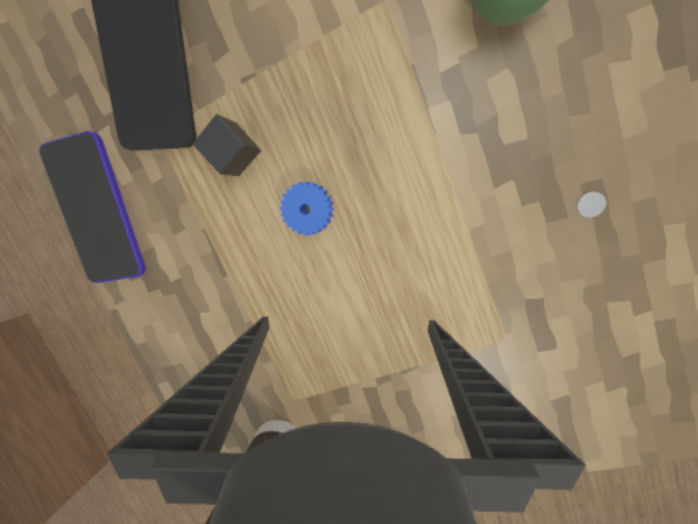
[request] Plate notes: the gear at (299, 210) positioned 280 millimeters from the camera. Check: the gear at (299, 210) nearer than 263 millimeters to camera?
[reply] nope
